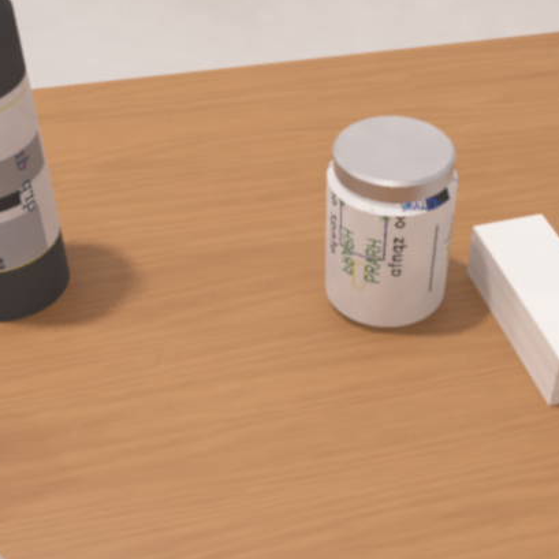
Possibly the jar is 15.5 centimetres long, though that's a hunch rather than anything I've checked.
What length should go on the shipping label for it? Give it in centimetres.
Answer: 12.6
